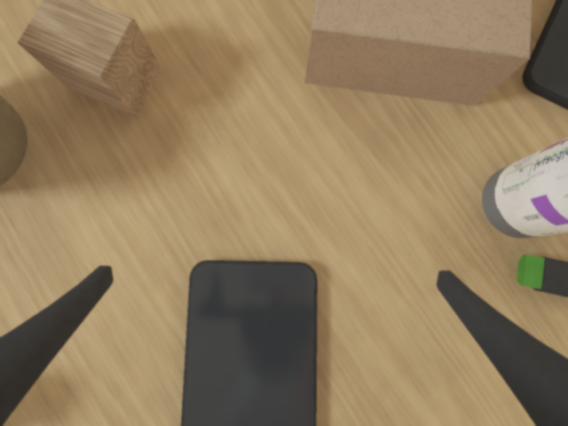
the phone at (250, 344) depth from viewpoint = 22 cm.
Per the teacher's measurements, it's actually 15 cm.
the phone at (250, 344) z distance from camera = 15 cm.
